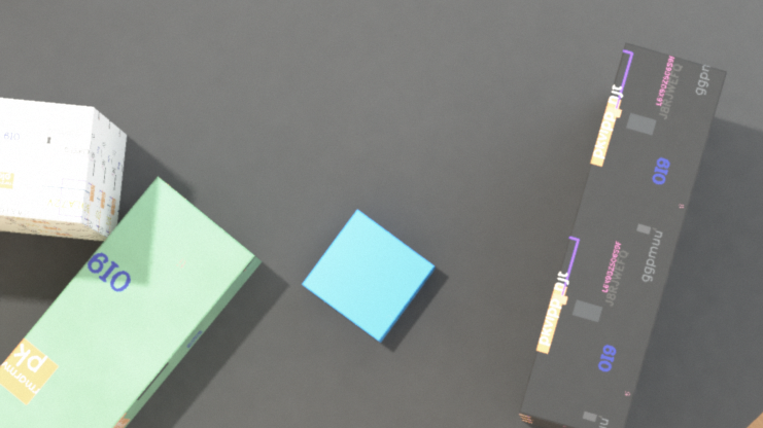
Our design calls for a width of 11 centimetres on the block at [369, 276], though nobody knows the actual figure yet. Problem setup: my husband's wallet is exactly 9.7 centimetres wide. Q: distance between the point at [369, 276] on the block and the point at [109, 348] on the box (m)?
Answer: 0.15
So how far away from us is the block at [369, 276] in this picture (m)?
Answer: 2.77
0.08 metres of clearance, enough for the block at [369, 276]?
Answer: Yes
